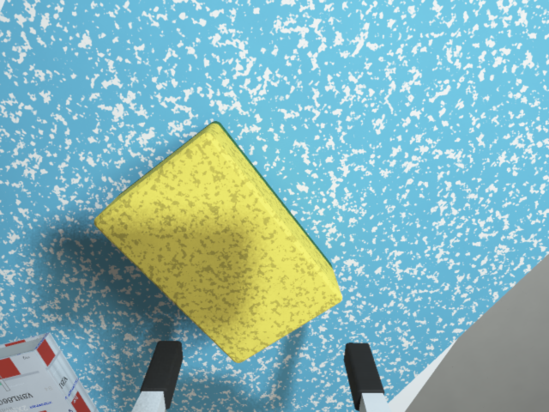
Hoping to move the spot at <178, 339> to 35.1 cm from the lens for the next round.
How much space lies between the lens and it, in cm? 25.3
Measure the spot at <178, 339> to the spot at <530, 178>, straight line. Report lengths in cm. 23.8
